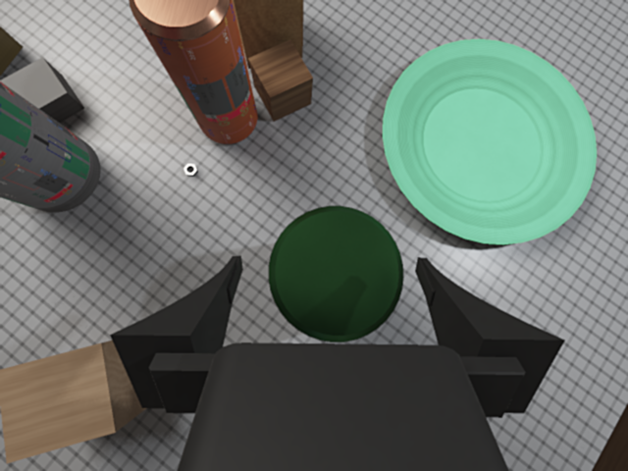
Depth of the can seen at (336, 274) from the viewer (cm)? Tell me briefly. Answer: Roughly 17.9 cm.
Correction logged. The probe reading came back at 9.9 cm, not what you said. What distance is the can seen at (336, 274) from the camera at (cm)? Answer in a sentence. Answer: That's given as 9.9 cm.
